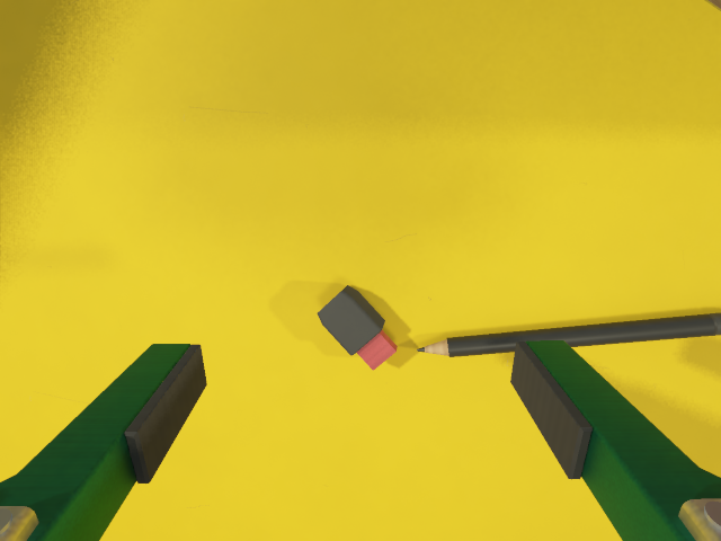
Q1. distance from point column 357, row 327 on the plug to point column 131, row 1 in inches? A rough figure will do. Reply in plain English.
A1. Somewhere around 8 inches.

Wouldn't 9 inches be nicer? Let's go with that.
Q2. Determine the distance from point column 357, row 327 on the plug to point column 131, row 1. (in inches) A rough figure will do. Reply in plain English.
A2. My estimate is 8 inches.

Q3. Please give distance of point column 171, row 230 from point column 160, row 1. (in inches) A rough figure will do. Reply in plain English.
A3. Looks like 5 inches.

